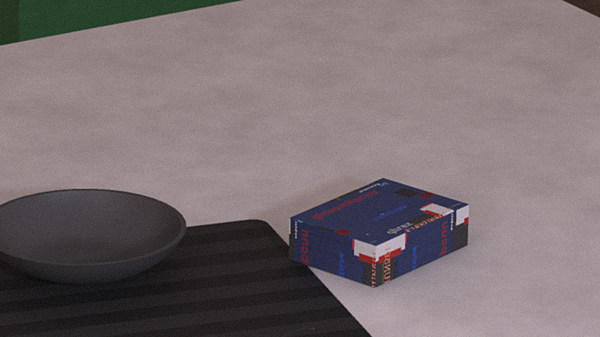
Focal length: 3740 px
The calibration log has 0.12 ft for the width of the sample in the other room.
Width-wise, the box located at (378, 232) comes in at 0.3 ft.
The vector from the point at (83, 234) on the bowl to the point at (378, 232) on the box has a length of 0.6 ft.
